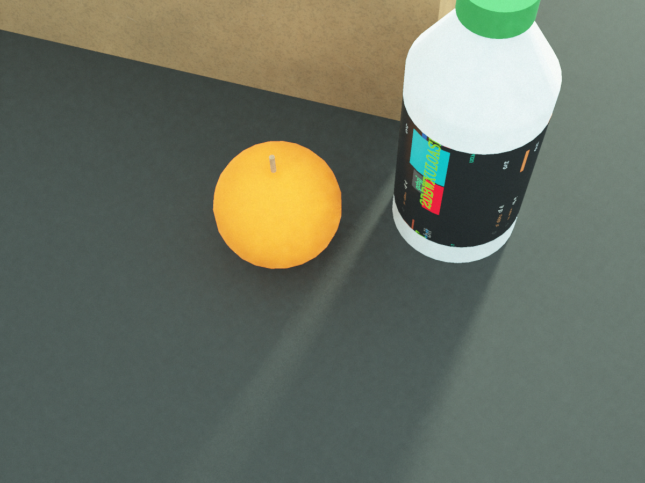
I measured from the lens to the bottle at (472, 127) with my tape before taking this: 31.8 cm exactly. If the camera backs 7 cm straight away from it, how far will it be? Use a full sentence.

Going by the figure you gave, it's 38.8 cm.

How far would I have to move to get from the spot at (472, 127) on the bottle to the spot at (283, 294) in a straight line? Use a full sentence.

A string stretched from the spot at (472, 127) on the bottle to the spot at (283, 294) would measure 13.2 cm.

